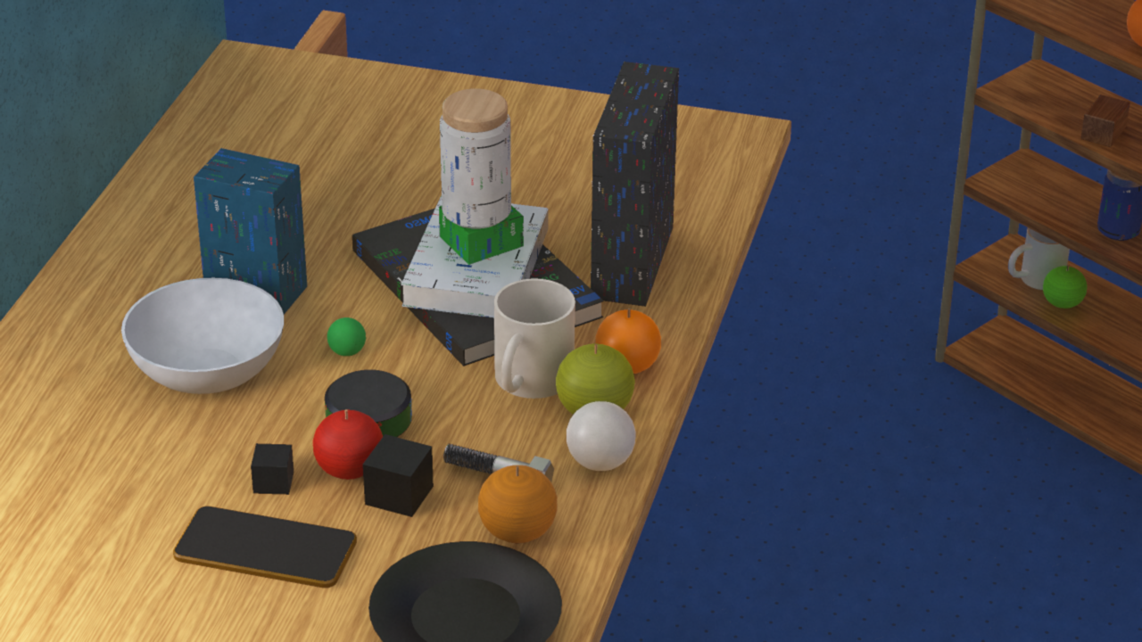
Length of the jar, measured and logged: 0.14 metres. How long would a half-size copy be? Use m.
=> That would be 0.07 metres.
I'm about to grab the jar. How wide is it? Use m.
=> 0.07 metres
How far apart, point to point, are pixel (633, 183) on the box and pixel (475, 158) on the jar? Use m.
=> I get 0.16 metres.
